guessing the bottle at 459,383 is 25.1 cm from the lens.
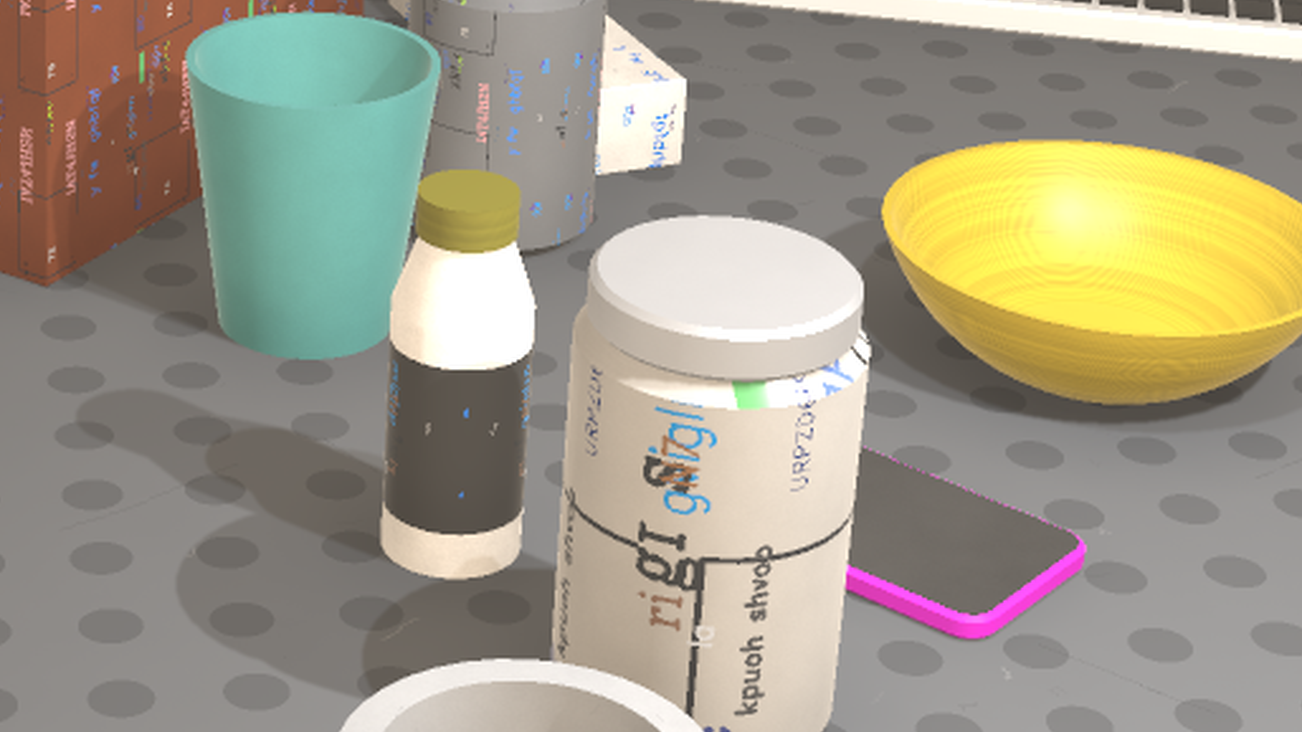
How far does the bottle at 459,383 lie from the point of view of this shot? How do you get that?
Real span ~ 12.4 cm
Edge pixels: (449, 577), (469, 169)
Span in pixels = sqrt((469 - 449)**2 + (577 - 169)**2) = 408 px
Focal length ~ 3380 px
Depth = focal length * real span / span in pixels = 3380 * 12.4 / 408 = 102.7 cm
